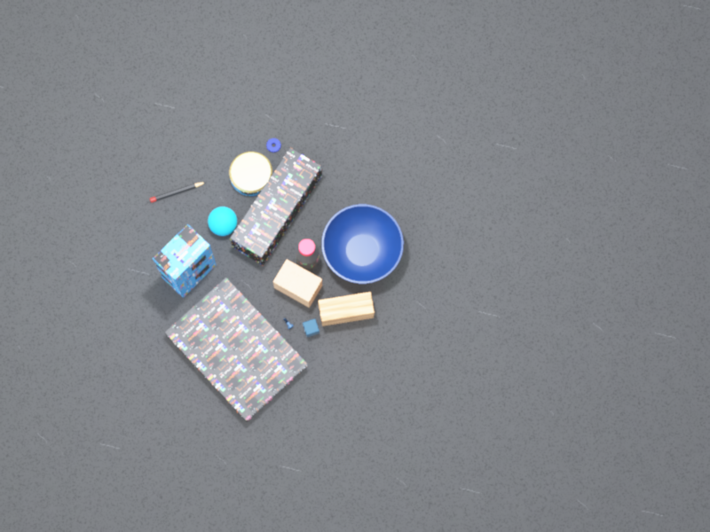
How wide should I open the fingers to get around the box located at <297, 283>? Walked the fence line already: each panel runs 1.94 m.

0.06 m

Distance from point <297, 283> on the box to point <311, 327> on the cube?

0.09 m

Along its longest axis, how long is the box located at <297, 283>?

0.08 m

